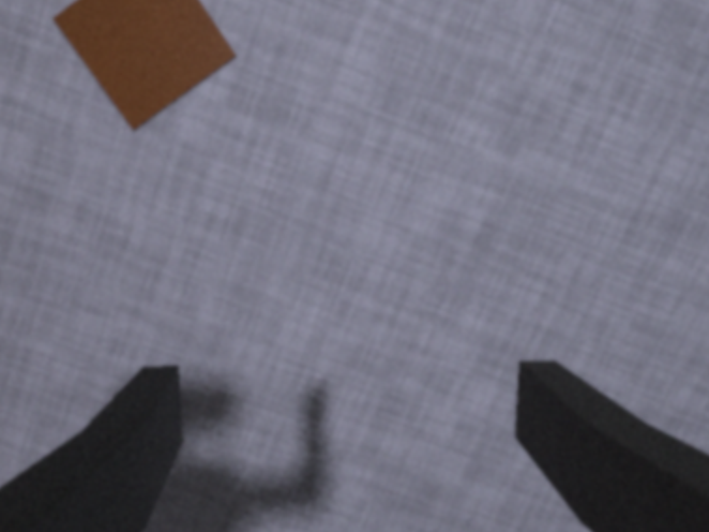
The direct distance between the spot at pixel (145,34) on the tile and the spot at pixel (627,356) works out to 41 centimetres.
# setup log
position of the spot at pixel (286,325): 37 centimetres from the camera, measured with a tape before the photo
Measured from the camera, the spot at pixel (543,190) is 37 centimetres away.
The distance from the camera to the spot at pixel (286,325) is 37 centimetres.
